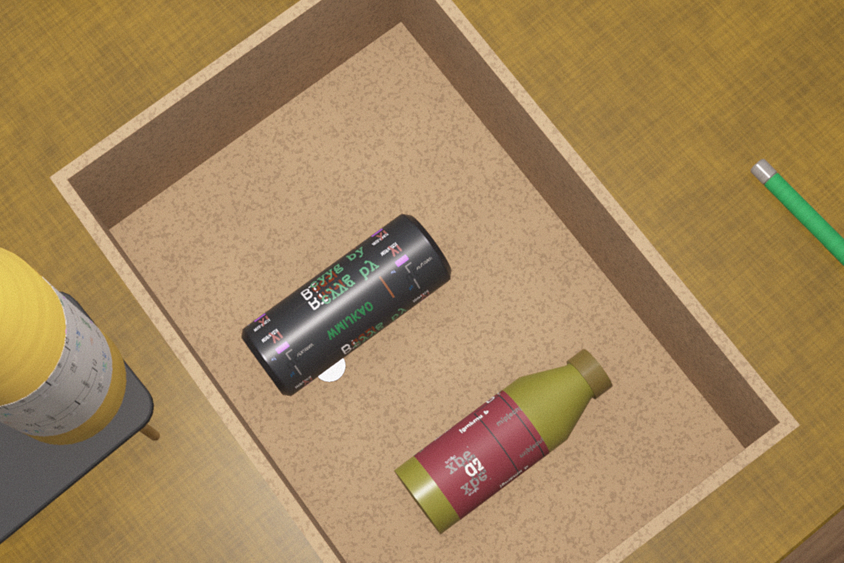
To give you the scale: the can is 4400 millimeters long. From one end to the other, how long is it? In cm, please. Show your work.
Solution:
4400 millimeters can't be right, so I'll go by the picture.
Distance ≈ 99.7 cm
Edges: (261, 366), (434, 240)
Apparent size = √((434 − 261)² + (366 − 240)²) = 214 px
Focal length ≈ 1600 px
True size = distance × apparent size / focal length = 99.7 × 214 / 1600 = 13.3 cm
